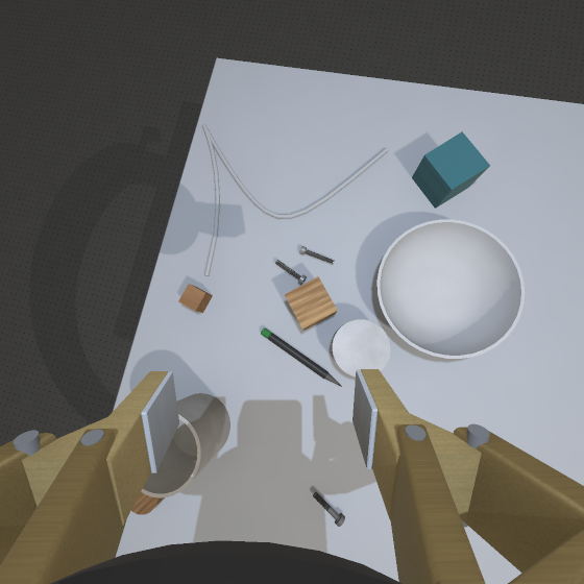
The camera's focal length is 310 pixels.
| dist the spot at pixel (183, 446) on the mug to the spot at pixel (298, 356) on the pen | 16.1 centimeters. |
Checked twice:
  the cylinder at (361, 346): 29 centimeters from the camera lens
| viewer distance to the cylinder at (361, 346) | 29 centimeters. |
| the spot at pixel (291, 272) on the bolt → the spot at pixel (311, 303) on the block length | 5.3 centimeters. |
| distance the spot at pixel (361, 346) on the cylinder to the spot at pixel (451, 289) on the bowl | 11.6 centimeters. |
